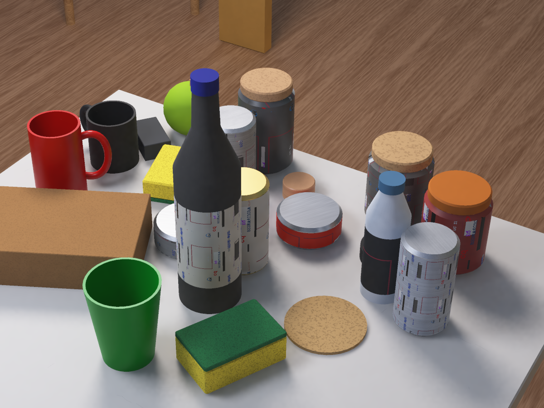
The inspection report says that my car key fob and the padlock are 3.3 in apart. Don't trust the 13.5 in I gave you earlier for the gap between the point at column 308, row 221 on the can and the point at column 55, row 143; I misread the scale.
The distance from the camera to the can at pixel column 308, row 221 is 53.8 in.
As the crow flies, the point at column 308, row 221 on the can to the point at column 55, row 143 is 13.3 in.
